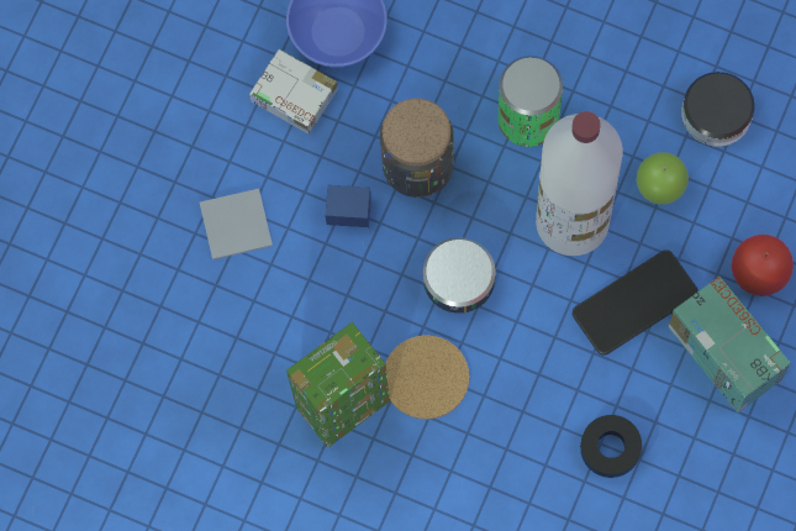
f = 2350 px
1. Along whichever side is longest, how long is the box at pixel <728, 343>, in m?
0.14 m
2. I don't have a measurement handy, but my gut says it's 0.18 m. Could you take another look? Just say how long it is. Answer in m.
0.14 m
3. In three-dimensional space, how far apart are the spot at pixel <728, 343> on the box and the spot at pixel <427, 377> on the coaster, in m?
0.35 m
